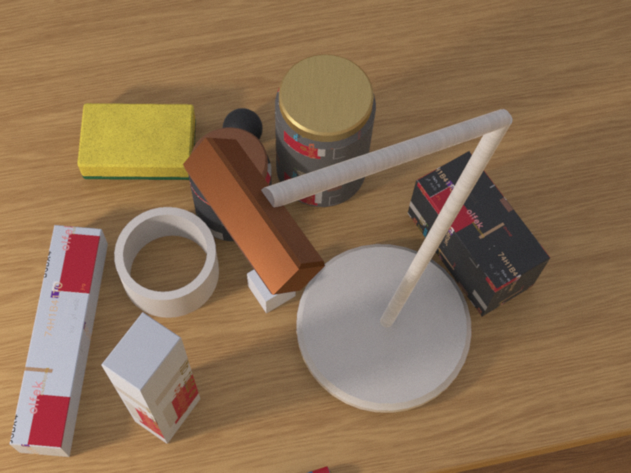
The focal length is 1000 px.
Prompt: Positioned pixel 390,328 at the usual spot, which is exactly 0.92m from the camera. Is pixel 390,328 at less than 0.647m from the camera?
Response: no

